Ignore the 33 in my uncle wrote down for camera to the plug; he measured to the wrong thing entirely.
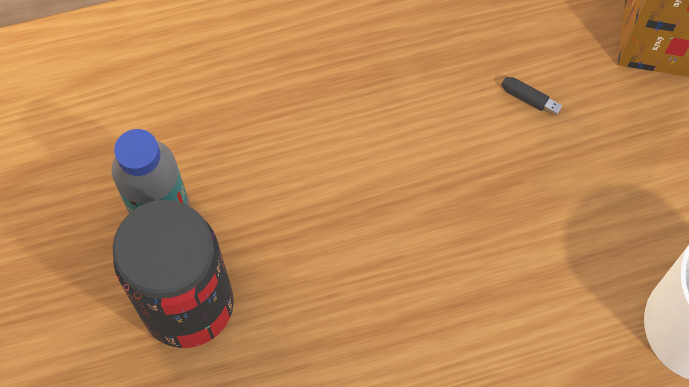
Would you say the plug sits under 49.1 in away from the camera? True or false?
true
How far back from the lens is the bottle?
32.9 in
